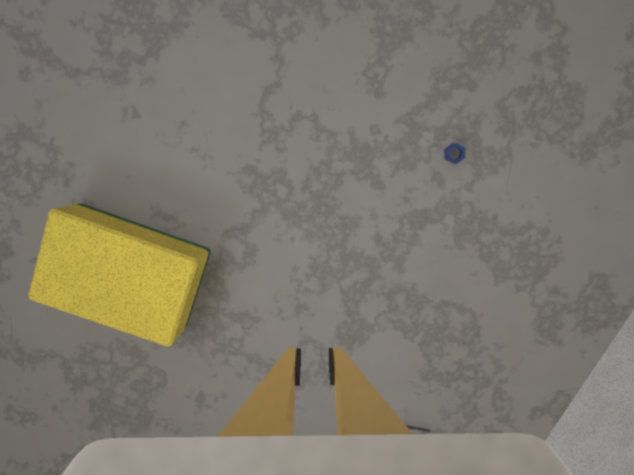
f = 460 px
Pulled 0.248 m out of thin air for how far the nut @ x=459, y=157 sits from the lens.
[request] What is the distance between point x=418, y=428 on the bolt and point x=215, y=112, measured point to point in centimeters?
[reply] 28.6
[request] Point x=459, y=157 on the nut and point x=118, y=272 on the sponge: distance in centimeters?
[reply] 24.6
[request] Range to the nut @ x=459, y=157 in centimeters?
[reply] 32.1
